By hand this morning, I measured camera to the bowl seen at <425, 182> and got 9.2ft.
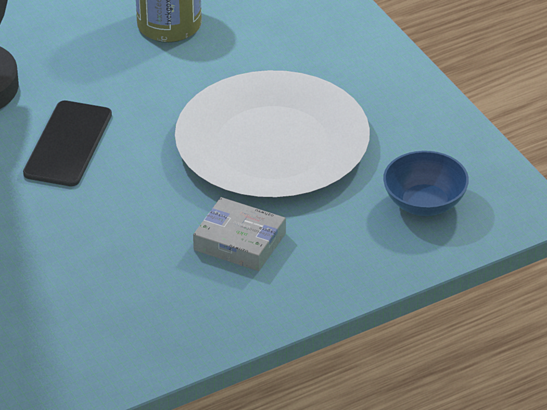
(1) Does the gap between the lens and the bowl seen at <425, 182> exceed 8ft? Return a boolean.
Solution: True
